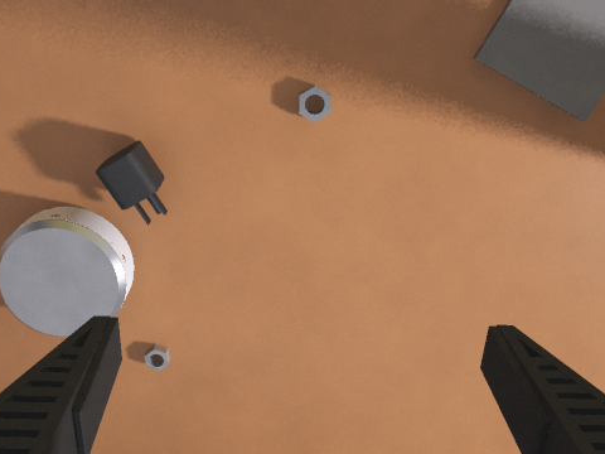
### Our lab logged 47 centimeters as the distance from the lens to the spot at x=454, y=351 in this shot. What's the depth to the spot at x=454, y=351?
47 centimeters

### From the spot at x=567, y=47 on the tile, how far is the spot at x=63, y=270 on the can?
around 34.4 centimeters

